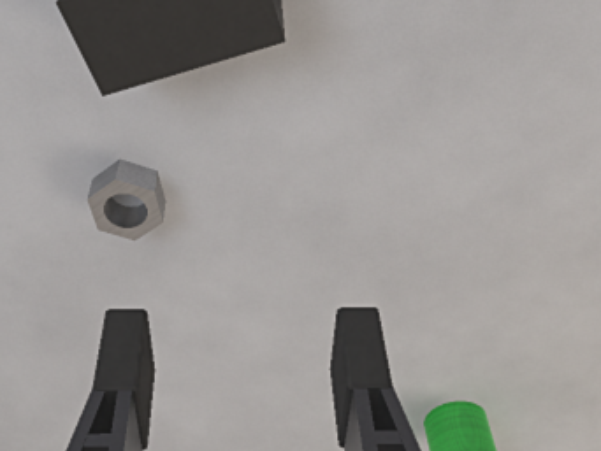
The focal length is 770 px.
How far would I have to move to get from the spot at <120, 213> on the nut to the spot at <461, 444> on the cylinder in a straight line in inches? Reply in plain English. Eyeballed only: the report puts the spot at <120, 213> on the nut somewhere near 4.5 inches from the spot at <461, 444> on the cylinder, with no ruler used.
A string stretched from the spot at <120, 213> on the nut to the spot at <461, 444> on the cylinder would measure 7.8 inches.

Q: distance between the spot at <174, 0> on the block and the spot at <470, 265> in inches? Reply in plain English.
Between the spot at <174, 0> on the block and the spot at <470, 265>, the distance is 6.9 inches.

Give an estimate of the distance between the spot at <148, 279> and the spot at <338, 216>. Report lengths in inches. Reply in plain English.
Between the spot at <148, 279> and the spot at <338, 216>, the distance is 3.4 inches.

